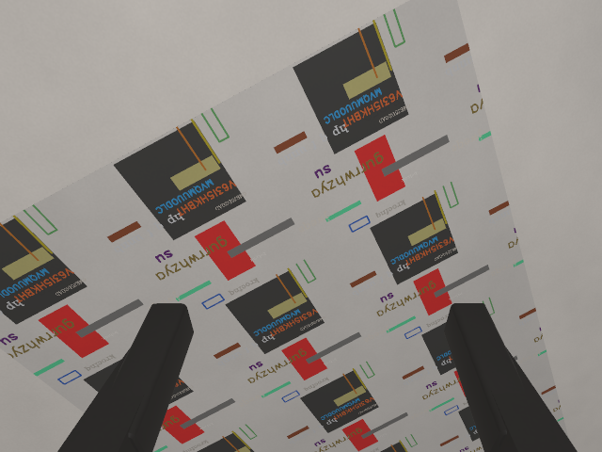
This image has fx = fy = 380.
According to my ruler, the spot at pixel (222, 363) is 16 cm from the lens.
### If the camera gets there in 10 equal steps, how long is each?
1.6 cm

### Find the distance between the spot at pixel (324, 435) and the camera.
about 18.8 cm

